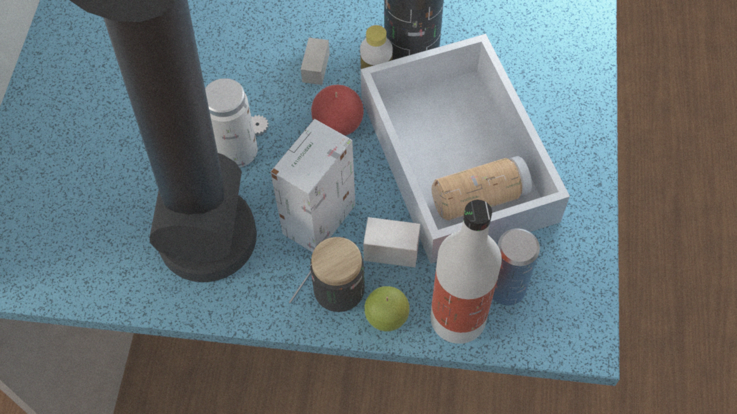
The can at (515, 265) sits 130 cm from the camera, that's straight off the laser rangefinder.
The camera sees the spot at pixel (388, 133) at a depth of 148 cm.
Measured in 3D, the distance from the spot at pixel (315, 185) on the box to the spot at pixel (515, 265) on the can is 30 cm.
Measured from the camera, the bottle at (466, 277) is 121 cm away.
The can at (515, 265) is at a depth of 130 cm.
